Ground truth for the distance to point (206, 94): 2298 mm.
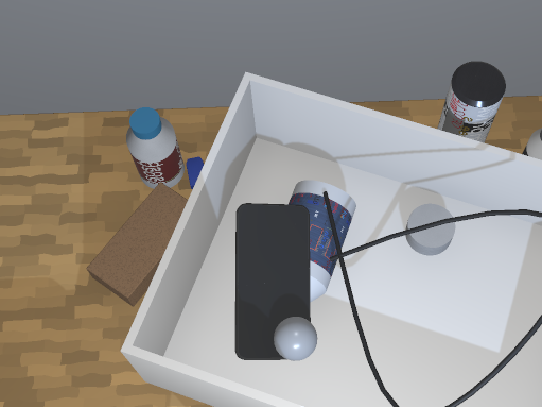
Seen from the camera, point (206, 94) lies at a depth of 2298 mm.
